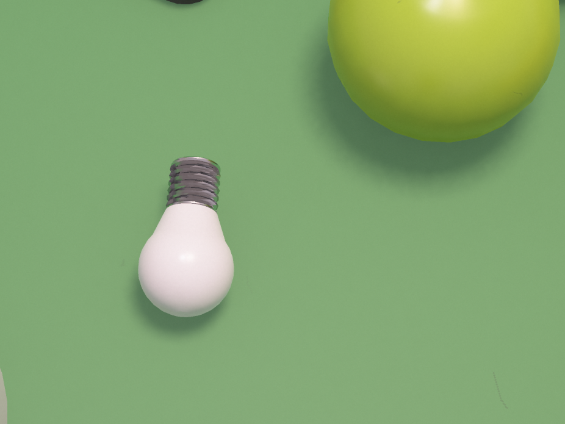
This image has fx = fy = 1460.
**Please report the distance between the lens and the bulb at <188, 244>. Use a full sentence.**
The depth of the bulb at <188, 244> is 369 mm.

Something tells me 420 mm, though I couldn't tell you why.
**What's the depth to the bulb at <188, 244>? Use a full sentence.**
Along the camera's viewing axis, the bulb at <188, 244> is 369 mm out.

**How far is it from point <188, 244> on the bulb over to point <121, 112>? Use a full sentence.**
As the crow flies, point <188, 244> on the bulb to point <121, 112> is 59 mm.

